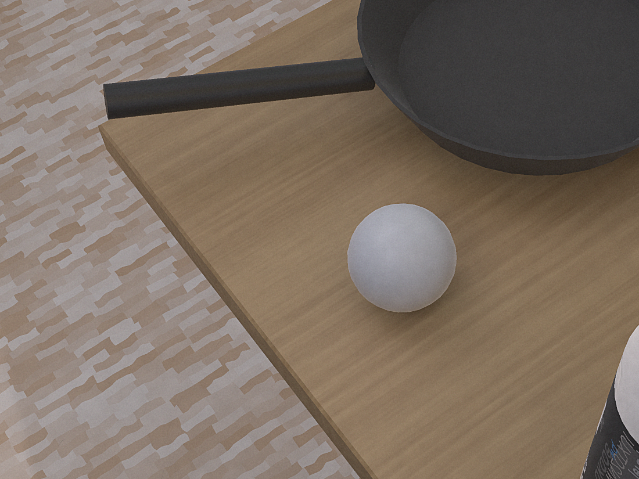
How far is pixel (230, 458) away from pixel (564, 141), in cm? roughly 83.3 cm
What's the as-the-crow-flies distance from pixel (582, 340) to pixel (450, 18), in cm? roughly 27.1 cm
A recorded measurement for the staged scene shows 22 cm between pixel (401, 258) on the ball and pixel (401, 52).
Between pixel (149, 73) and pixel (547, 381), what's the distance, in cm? roughly 135.6 cm
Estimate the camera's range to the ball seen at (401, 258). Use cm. roughly 57.1 cm
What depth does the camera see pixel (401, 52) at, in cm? roughly 73.7 cm
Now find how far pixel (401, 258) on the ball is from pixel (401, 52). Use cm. 22 cm
